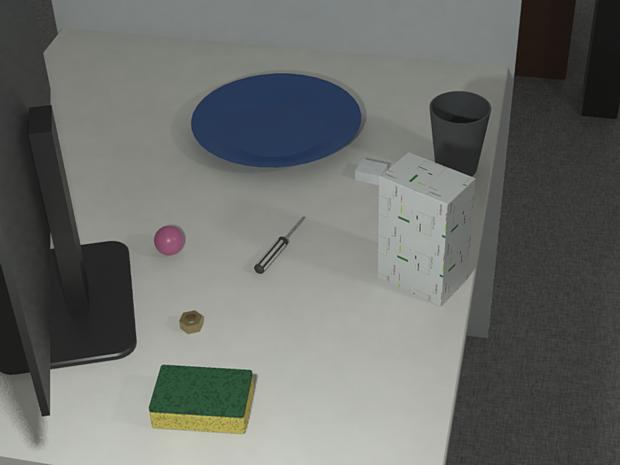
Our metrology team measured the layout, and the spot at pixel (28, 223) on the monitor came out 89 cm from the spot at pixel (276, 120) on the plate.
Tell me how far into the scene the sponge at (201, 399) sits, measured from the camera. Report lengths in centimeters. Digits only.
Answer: 166.3
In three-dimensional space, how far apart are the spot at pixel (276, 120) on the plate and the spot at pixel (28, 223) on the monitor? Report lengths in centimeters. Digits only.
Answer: 89
